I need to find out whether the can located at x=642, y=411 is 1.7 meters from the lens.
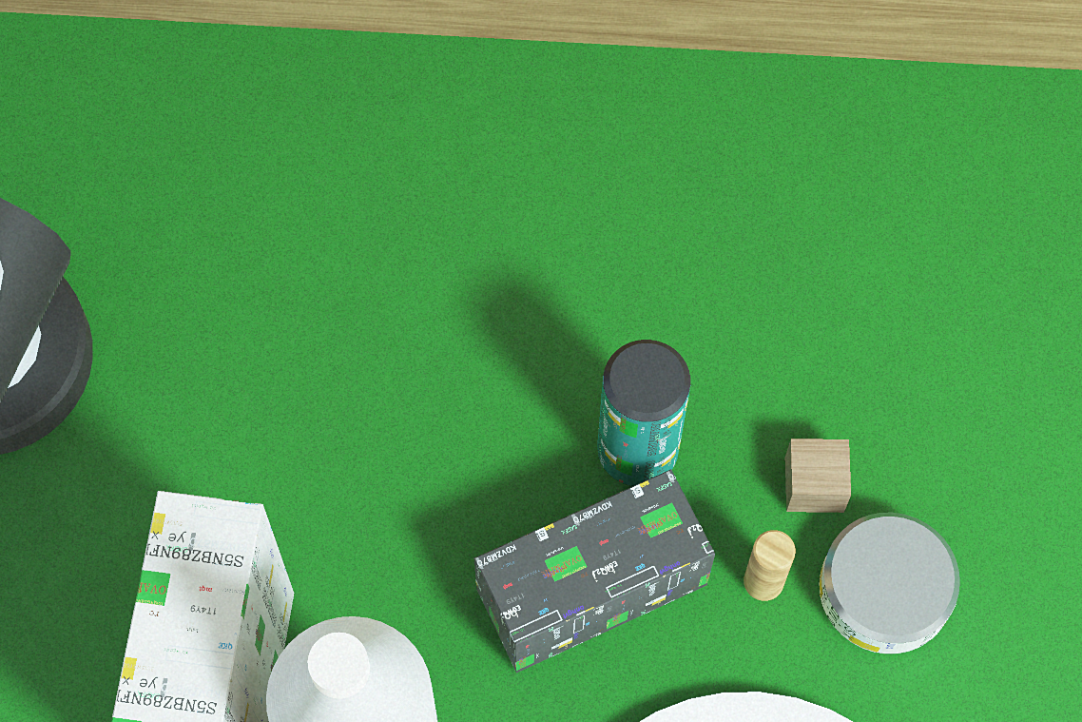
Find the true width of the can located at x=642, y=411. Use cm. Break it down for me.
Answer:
Depth: about 141.5 cm
Edge pixels: (600, 409), (684, 416)
Apparent span = sqrt((684 - 600)^2 + (416 - 409)^2) = 84 px
Focal length: about 2330 px
Physical span = depth * apparent span / focal length = 141.5 * 84 / 2330 = 5.1 cm
